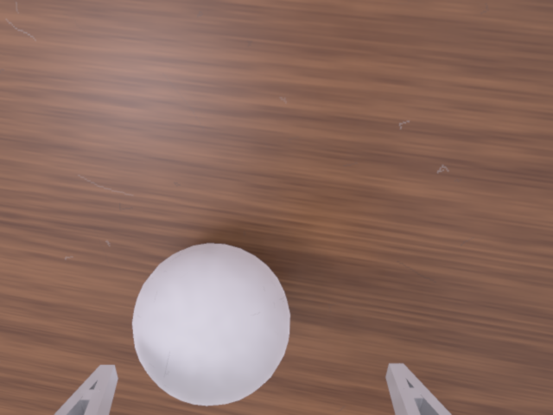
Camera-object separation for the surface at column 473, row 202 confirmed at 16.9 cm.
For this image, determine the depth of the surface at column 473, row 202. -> 16.9 cm
